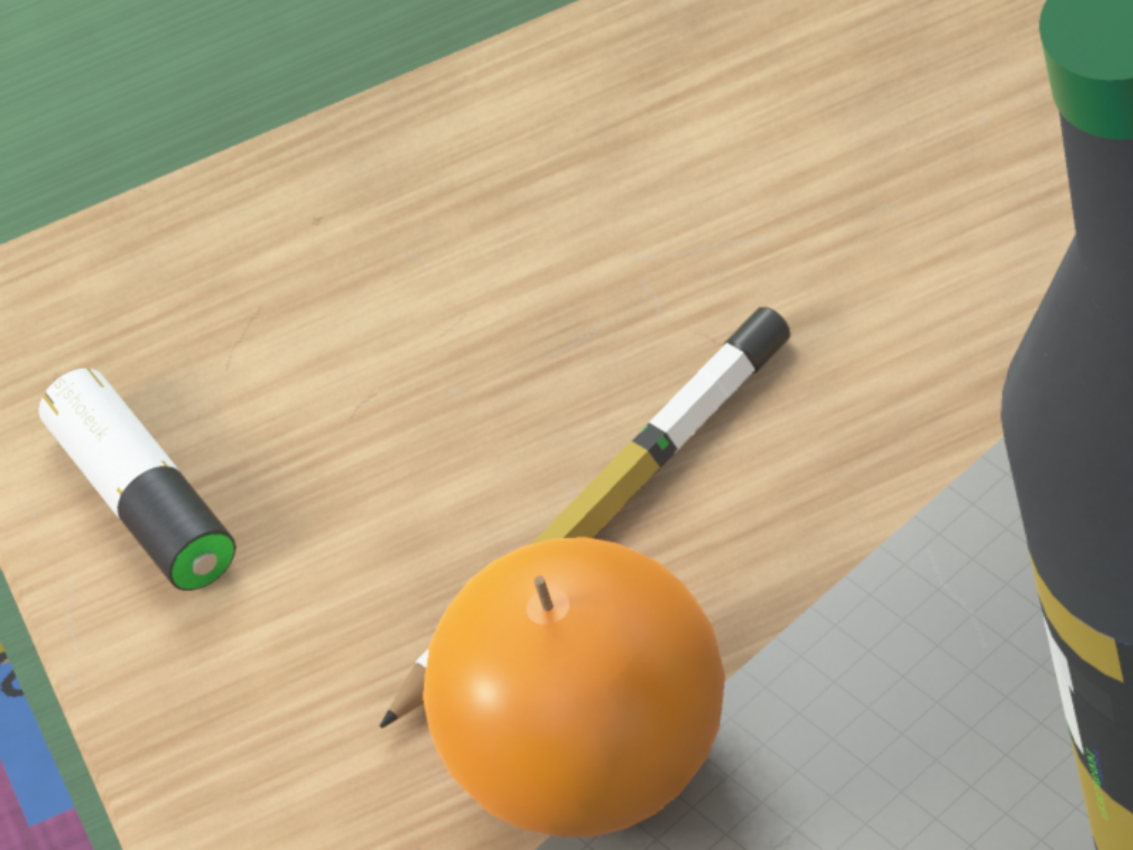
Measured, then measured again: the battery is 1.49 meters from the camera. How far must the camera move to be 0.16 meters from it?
1.33 meters
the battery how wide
0.02 meters
